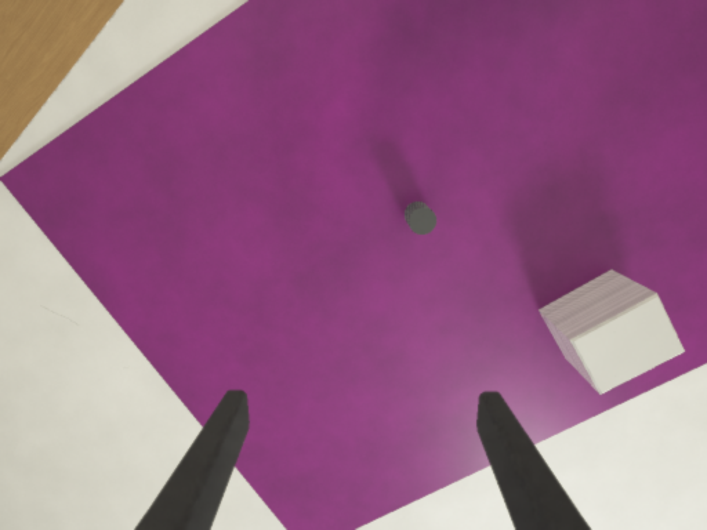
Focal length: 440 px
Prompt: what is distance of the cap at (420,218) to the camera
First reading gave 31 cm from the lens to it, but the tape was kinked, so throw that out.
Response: 29 cm

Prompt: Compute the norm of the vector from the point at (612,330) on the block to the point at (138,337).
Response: 34 cm

